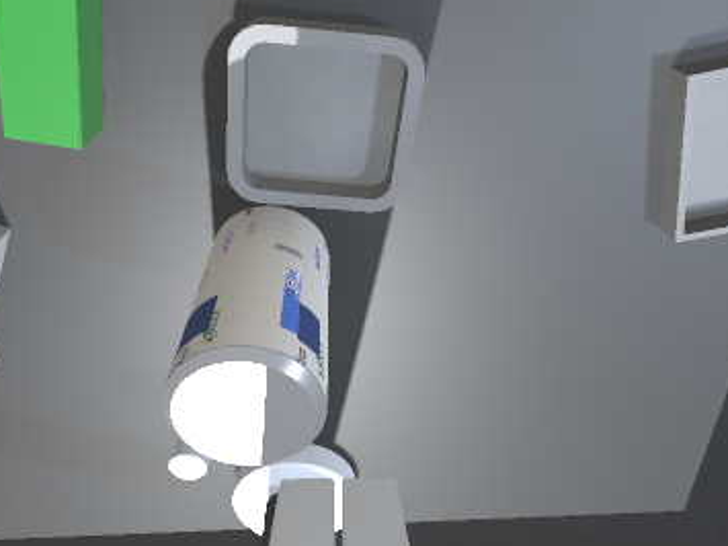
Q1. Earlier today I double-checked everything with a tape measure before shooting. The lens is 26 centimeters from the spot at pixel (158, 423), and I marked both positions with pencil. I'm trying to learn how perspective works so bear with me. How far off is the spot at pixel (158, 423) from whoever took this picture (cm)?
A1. Depth: 26 centimeters.

